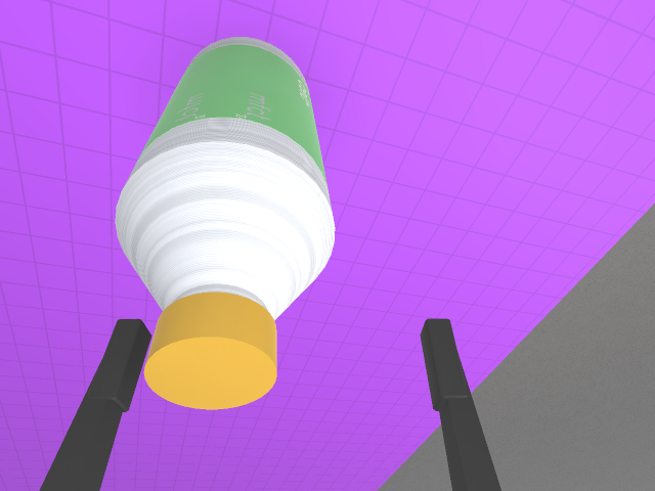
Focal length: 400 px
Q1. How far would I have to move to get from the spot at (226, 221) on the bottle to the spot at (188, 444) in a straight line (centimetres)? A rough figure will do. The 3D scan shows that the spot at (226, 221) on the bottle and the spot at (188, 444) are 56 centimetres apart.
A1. Using the given value, 56 centimetres.

